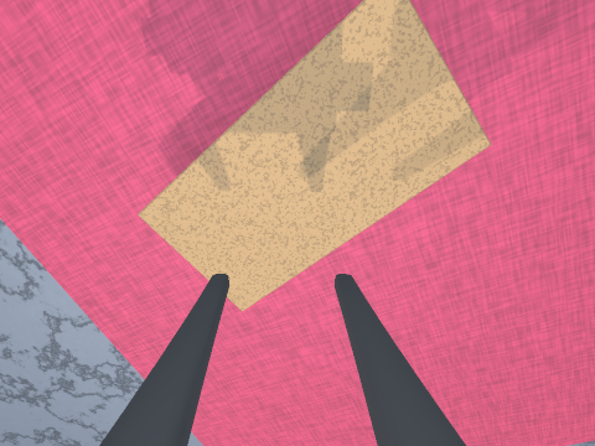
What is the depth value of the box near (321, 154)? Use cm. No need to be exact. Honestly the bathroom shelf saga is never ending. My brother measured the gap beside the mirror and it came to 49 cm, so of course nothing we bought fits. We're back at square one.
14

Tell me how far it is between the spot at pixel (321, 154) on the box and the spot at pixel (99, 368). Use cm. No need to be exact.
202

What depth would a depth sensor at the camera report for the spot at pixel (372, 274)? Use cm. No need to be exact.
25

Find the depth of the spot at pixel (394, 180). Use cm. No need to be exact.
15

